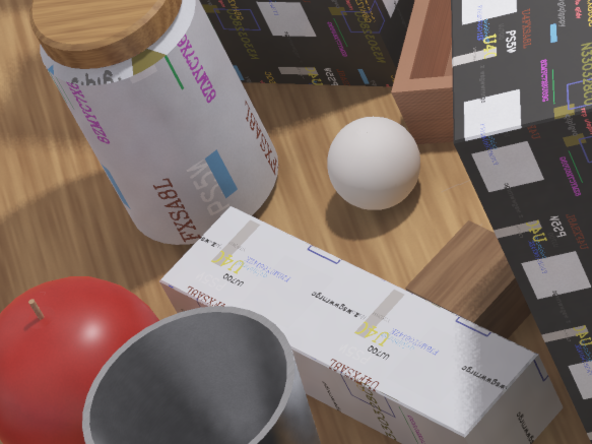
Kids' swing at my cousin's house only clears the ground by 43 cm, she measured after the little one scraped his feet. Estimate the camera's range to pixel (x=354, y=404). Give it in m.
1.45 meters
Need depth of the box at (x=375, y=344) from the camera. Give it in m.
1.44 meters
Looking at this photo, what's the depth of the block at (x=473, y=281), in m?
1.46 meters
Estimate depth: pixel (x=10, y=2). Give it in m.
1.72 meters
